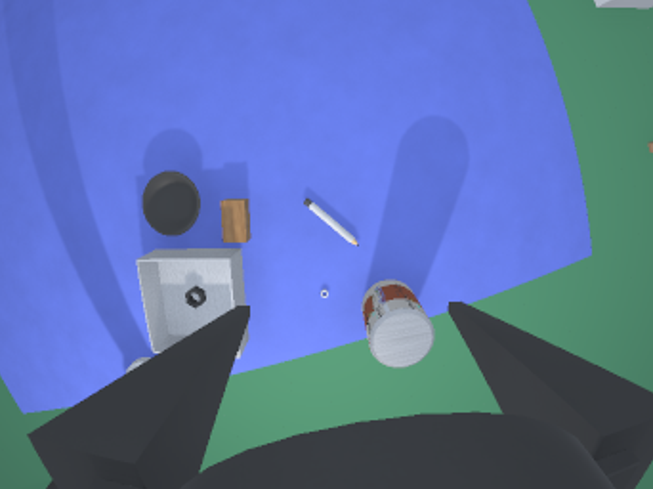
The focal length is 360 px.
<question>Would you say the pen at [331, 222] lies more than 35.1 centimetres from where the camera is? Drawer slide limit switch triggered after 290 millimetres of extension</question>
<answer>yes</answer>
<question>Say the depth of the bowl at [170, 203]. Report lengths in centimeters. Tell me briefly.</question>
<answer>Estimated at 45.4 centimetres.</answer>
